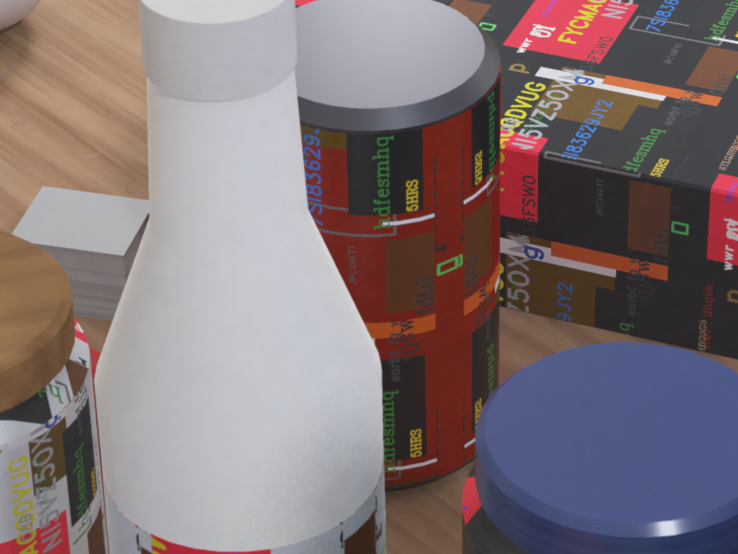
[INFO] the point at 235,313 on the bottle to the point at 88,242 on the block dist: 0.281m
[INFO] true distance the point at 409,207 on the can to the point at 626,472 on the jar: 0.161m
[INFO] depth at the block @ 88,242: 0.863m
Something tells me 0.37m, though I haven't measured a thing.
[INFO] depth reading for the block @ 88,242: 0.863m
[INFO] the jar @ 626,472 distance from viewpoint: 0.604m
